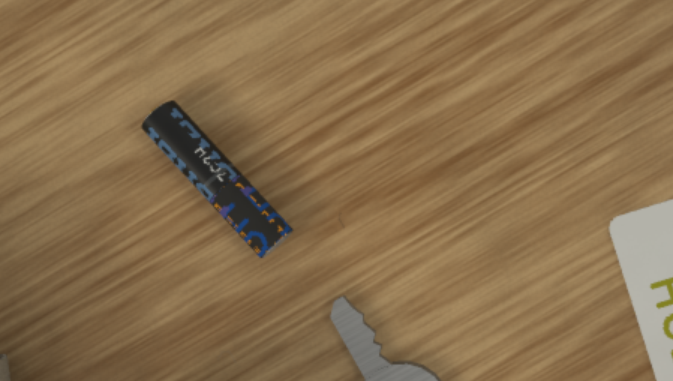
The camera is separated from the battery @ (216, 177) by 22.8 centimetres.
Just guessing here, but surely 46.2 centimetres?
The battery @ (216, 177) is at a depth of 22.8 centimetres.
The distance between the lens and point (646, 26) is 21.7 centimetres.
